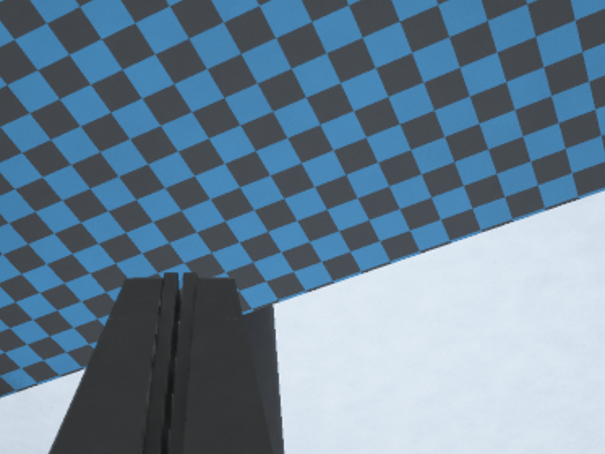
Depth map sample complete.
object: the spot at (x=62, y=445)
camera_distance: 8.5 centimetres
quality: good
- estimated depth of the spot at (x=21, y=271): 27.1 centimetres.
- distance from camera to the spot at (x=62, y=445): 8.5 centimetres.
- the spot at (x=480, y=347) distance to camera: 170.7 centimetres.
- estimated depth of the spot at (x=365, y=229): 27.1 centimetres.
